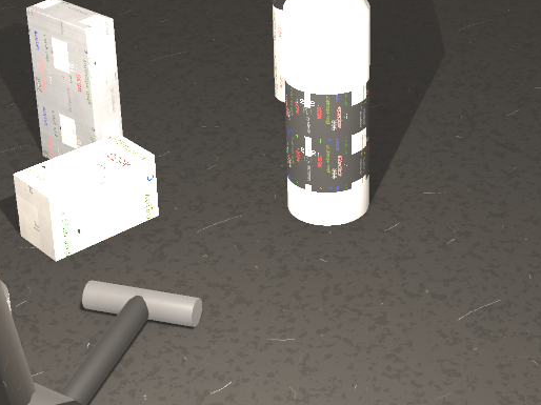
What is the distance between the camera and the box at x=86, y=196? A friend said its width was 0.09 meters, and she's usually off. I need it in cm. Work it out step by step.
Actual size ≈ 9.8 cm
Edges: (70, 151), (105, 239)
Size in the image = √((105 - 70)² + (239 - 151)²) = 95 px
Focal length ≈ 1340 px
Distance = focal length · actual size / size in the image = 1340 · 9.8 / 95 = 138.2 cm
